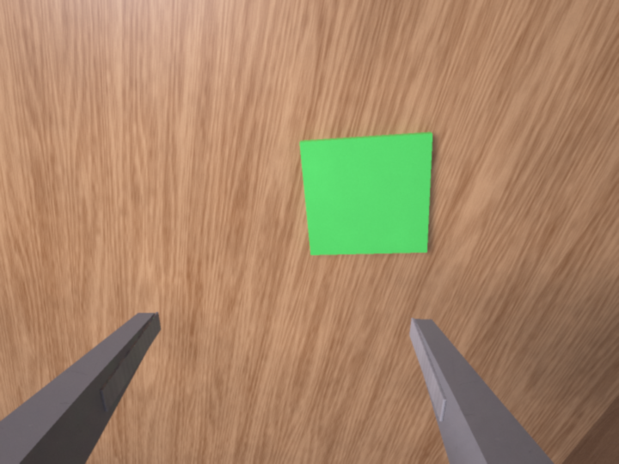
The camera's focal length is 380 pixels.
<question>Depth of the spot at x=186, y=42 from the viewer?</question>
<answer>0.188 m.</answer>
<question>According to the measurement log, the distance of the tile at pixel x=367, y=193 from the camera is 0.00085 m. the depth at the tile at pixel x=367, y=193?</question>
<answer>That 0.00085 m doesn't fit this picture. I'd estimate 0.206 m.</answer>
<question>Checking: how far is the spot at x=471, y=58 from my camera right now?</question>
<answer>0.177 m.</answer>
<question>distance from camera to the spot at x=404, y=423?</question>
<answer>0.284 m.</answer>
